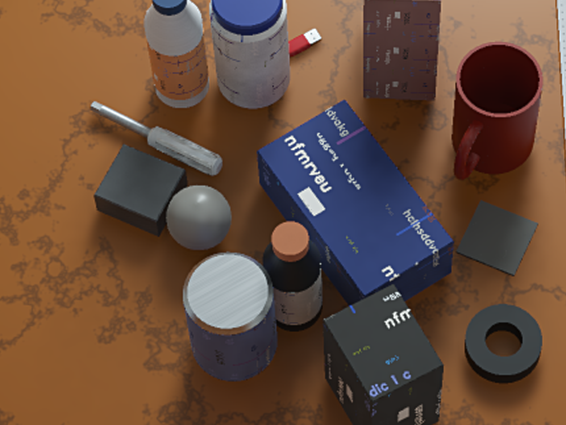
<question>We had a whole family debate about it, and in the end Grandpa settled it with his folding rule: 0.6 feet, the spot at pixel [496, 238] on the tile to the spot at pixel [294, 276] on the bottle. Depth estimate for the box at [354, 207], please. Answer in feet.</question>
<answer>~5.2 feet</answer>
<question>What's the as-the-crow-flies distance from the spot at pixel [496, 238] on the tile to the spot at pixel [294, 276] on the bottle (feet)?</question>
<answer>0.6 feet</answer>
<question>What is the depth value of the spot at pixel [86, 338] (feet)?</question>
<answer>~5.3 feet</answer>
